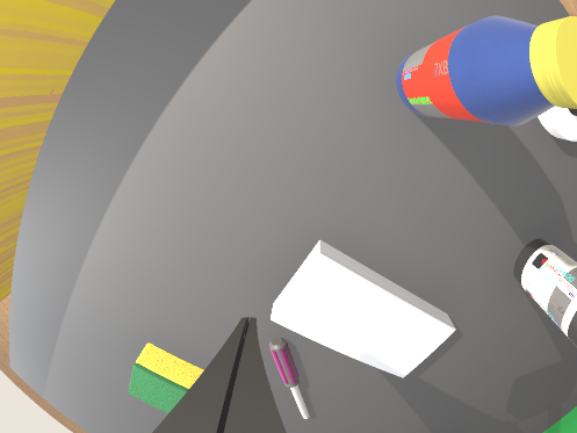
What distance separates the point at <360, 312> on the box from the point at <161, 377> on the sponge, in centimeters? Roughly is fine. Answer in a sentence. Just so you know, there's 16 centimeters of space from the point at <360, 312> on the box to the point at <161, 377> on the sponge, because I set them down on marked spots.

Measured point to point, the point at <360, 312> on the box and the point at <161, 377> on the sponge are 16 centimeters apart.

